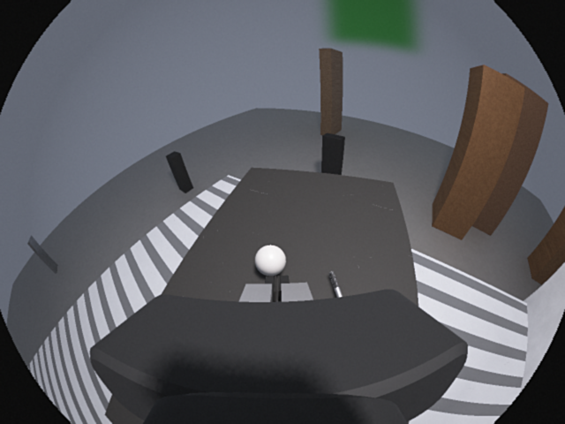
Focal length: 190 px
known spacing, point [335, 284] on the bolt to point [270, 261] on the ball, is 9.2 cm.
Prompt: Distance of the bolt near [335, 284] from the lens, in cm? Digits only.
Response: 22.5

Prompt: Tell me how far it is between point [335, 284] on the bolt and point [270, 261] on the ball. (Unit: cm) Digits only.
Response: 9.2

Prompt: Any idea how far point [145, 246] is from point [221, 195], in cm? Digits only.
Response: 21

